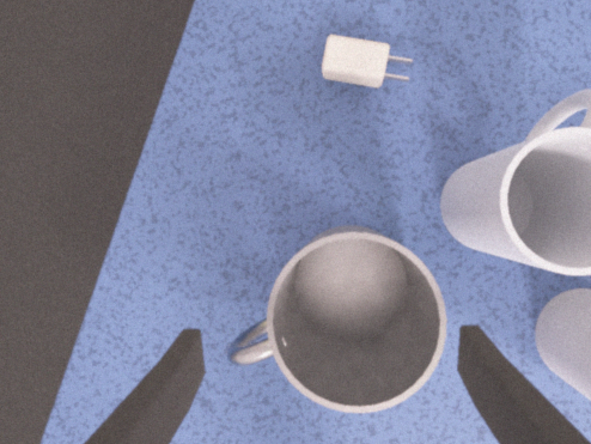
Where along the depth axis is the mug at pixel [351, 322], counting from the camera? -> The camera is 30.1 cm from the mug at pixel [351, 322].
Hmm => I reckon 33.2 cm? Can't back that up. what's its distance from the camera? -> It's roughly 30.1 cm from the lens.
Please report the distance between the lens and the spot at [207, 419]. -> 31.9 cm.
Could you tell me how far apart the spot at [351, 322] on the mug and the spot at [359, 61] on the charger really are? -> Roughly 18.2 cm.
